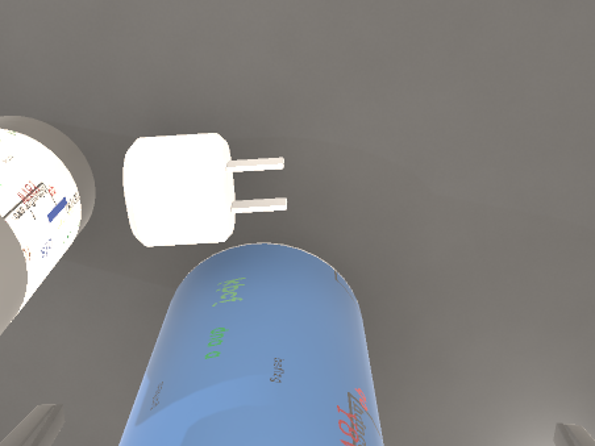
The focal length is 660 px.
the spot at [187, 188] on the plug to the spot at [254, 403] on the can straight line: 6.6 cm
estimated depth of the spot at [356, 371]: 16.8 cm
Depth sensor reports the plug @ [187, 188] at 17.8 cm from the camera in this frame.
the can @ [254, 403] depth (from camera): 13.7 cm
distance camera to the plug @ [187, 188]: 17.8 cm
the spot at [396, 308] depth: 22.4 cm
